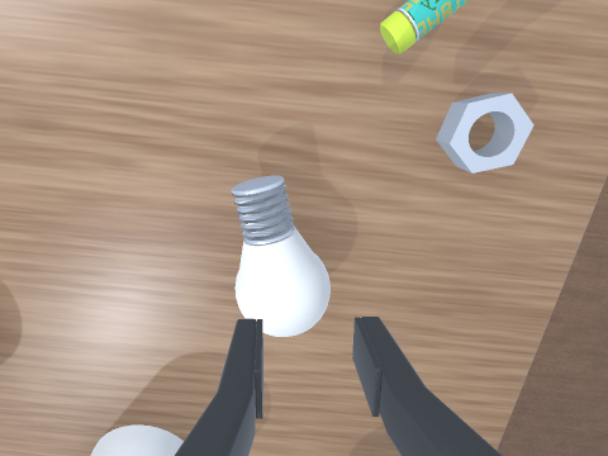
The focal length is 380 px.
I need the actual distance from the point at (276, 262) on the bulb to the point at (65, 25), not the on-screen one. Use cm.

15 centimeters

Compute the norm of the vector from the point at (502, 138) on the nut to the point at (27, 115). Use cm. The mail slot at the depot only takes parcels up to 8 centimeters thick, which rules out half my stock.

23 centimeters

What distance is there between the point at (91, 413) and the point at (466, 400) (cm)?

25 centimeters

